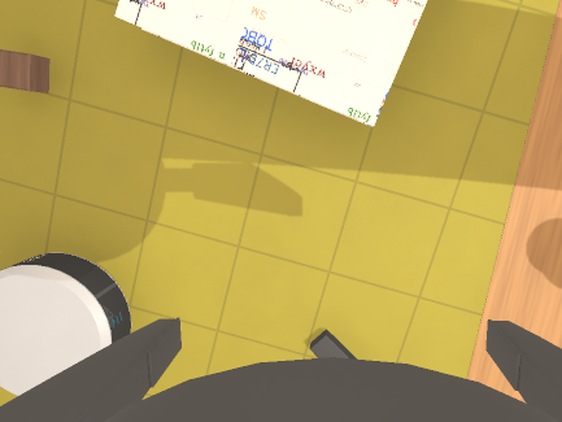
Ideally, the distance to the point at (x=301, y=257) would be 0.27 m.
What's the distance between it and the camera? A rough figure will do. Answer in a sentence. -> The range from the camera to the point at (x=301, y=257) is 0.29 m.
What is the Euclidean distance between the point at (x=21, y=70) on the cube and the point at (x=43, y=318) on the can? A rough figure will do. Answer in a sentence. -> A string stretched from the point at (x=21, y=70) on the cube to the point at (x=43, y=318) on the can would measure 0.14 m.
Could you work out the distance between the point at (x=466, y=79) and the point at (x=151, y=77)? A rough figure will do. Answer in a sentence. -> The direct distance between the point at (x=466, y=79) and the point at (x=151, y=77) works out to 0.18 m.
